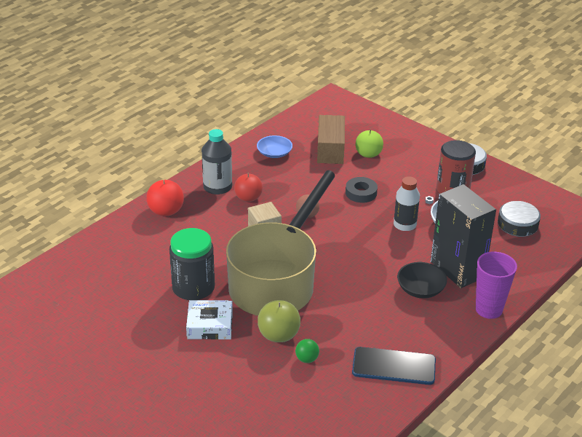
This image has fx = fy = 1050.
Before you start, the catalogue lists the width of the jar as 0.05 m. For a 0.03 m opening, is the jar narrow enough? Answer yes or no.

no

